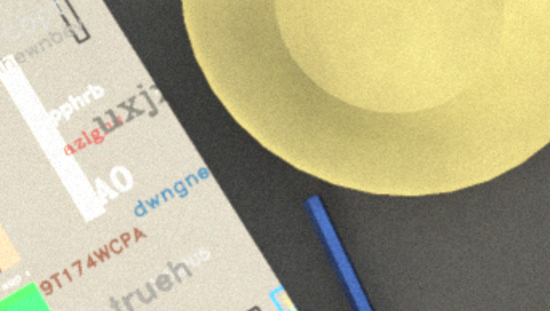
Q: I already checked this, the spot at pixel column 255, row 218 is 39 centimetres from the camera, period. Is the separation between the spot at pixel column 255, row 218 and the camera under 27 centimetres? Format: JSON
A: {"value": false}
